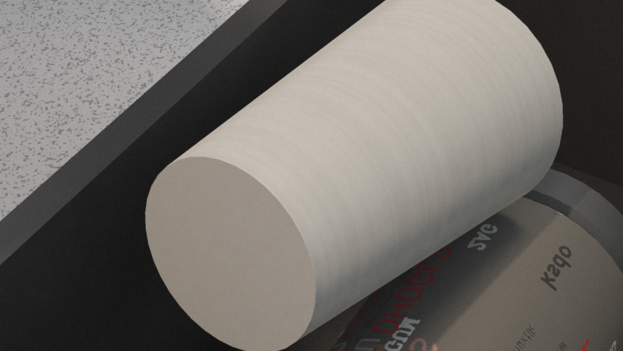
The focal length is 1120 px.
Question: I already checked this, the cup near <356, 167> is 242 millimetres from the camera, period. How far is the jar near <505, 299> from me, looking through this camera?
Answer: 298 millimetres

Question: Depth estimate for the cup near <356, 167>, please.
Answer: 242 millimetres

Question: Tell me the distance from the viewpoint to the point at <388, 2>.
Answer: 304 millimetres

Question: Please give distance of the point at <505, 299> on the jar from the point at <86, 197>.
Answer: 113 millimetres

